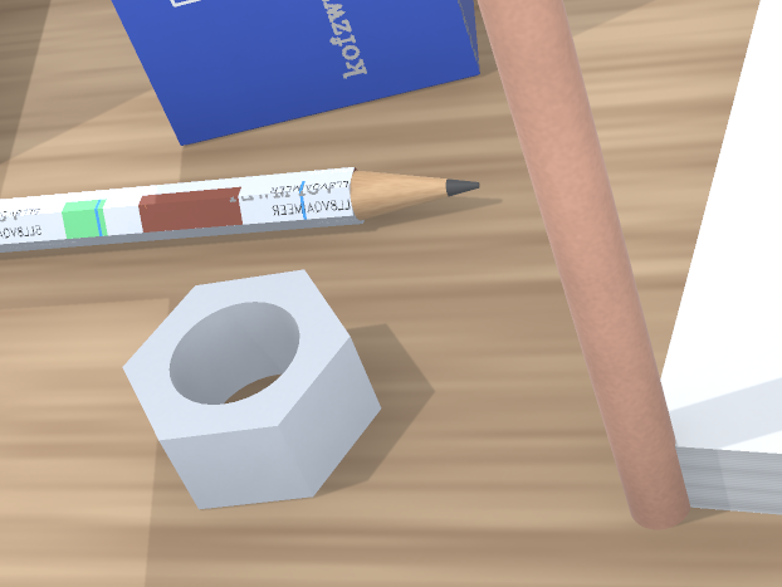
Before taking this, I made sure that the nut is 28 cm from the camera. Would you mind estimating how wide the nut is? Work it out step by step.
Depth ≈ 28.0 cm (from the question)
Edges: (159, 438), (351, 342)
Size in the image = √((351 - 159)² + (438 - 342)²) = 215 px
Focal length ≈ 1670 px
True size = depth × size in the image / focal length = 28.0 × 215 / 1670 = 3.6 cm
